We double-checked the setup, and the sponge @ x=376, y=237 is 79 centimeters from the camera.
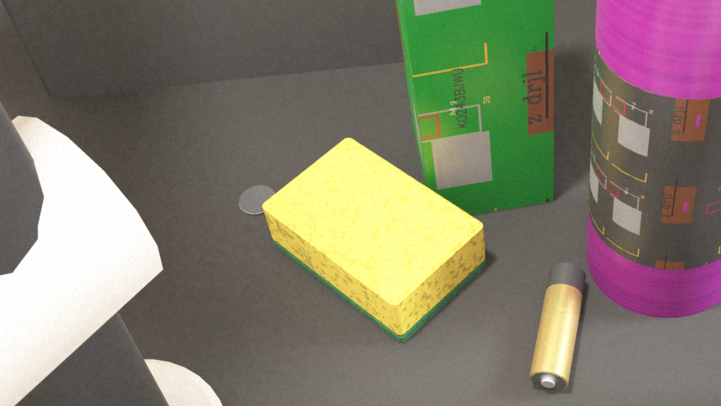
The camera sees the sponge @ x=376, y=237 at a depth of 79 centimeters.
